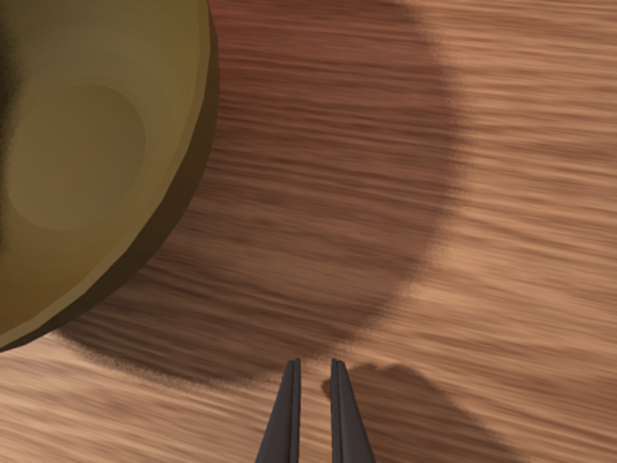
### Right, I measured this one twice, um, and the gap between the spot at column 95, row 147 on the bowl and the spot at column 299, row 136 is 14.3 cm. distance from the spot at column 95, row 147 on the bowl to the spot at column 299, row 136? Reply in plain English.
The answer is 14.3 cm.

